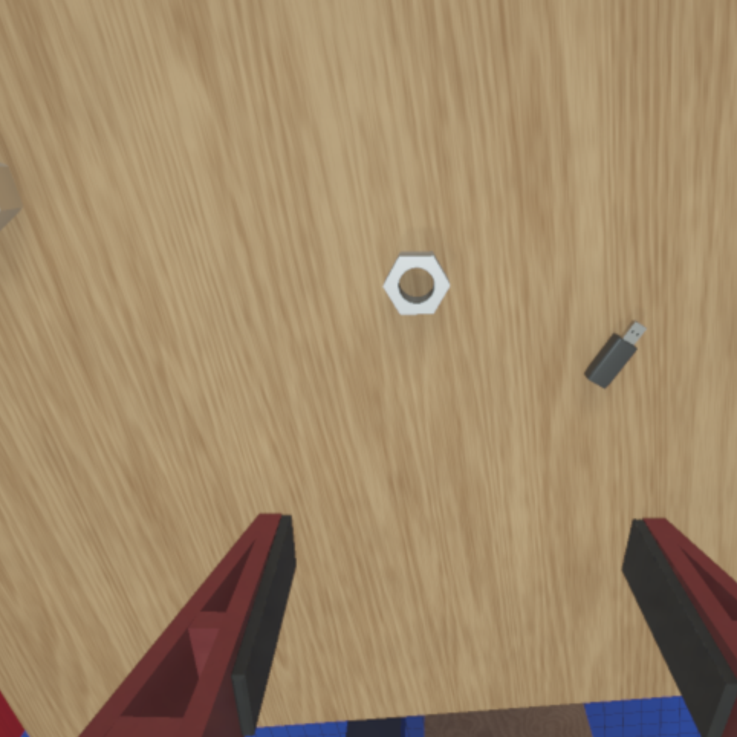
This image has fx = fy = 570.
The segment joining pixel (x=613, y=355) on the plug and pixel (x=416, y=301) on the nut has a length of 12 centimetres.
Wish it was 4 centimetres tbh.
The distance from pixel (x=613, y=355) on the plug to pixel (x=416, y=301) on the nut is 12 centimetres.
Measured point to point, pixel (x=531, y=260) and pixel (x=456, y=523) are 19 centimetres apart.
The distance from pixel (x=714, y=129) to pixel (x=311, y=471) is 31 centimetres.
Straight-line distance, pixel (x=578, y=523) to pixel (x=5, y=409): 40 centimetres.
